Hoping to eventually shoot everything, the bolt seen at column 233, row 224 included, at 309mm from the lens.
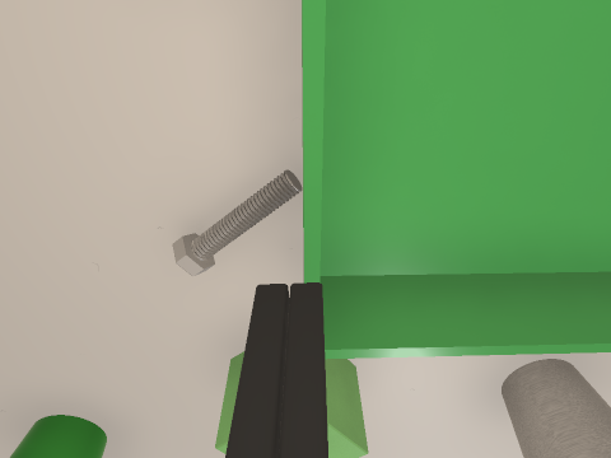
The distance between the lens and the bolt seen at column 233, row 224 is 181mm.
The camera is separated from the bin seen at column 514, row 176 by 182mm.
